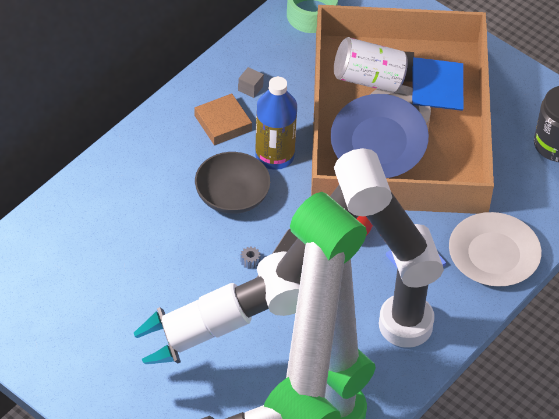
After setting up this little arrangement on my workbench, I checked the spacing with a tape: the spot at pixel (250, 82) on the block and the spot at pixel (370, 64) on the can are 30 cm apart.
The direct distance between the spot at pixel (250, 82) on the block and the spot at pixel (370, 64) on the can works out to 30 cm.
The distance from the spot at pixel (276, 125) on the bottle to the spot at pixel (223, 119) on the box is 20 cm.
